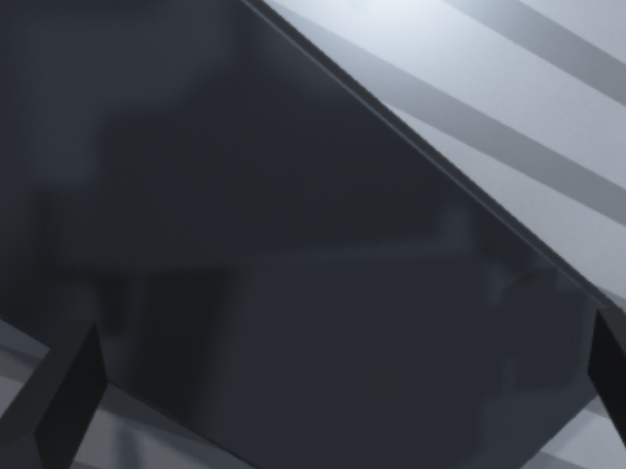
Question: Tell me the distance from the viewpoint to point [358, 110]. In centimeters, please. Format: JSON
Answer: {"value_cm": 12.3}

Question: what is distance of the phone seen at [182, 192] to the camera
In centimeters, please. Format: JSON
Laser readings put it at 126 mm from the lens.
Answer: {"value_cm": 12.6}

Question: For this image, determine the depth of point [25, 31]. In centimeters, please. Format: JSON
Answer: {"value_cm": 11.3}

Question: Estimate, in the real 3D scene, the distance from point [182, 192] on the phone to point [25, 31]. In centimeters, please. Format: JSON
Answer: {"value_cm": 3.7}

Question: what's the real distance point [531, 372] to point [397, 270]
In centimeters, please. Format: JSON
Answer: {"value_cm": 4}

